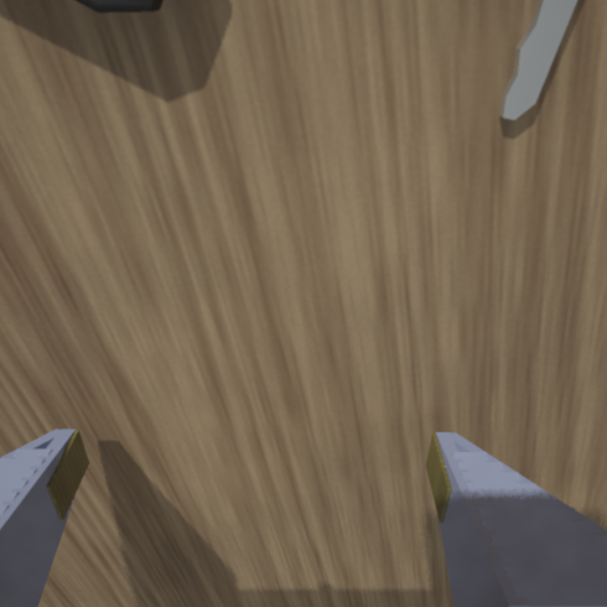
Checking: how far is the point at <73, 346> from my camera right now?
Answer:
About 110 mm.
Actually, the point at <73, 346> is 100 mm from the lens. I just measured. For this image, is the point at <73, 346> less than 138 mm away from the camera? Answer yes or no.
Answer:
Yes.
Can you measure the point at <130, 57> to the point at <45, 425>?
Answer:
About 79 mm.
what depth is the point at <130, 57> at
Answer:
About 73 mm.
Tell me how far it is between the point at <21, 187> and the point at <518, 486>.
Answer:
About 97 mm.
